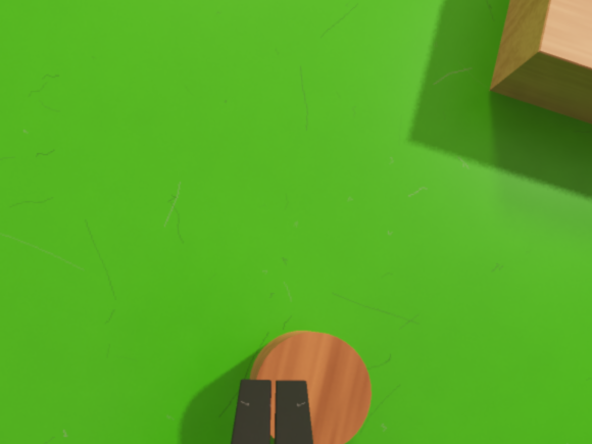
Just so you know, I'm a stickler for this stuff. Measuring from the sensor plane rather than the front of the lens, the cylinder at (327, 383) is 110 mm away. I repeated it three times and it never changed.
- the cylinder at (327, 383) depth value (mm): 110
